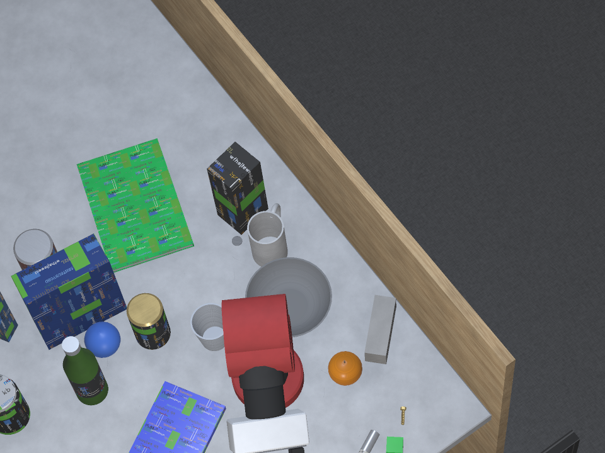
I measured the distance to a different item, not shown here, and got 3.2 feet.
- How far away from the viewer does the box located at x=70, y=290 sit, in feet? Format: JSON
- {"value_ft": 10.7}
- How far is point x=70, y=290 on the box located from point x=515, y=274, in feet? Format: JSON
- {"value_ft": 4.3}
